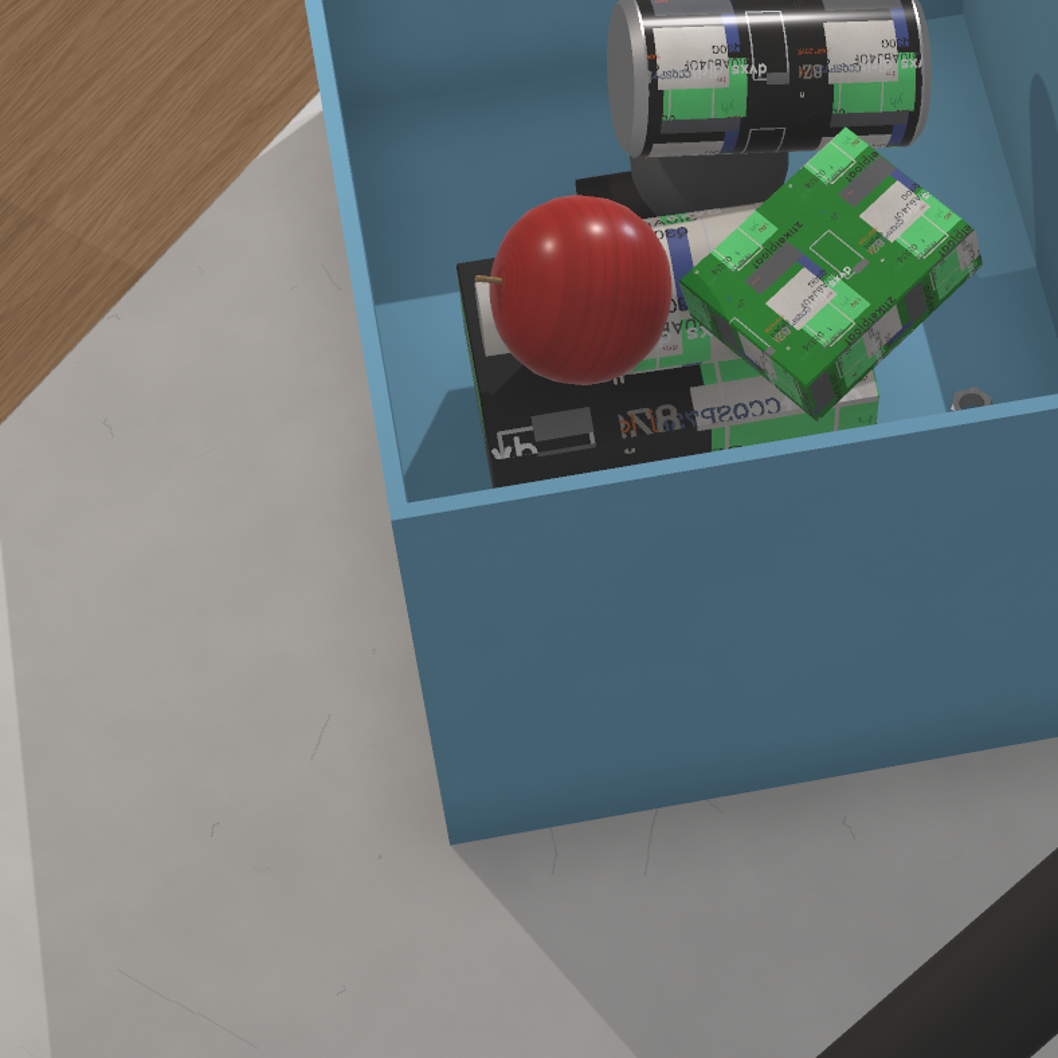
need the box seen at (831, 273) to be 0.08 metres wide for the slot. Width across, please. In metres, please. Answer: Maybe 0.1 metres.
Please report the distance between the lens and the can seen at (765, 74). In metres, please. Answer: About 1.66 metres from the camera.
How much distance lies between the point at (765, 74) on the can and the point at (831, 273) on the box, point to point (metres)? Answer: The distance is about 0.1 metres.
